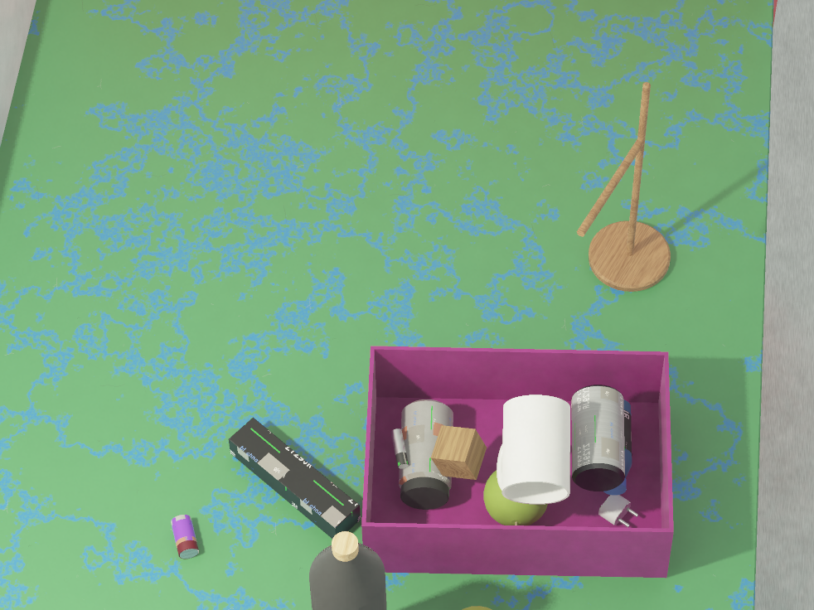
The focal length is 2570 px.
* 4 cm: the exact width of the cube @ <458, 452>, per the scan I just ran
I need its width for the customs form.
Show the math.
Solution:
Actual size ≈ 4.0 cm (from the question)
No estimate is needed, so the answer is 4.0 cm.
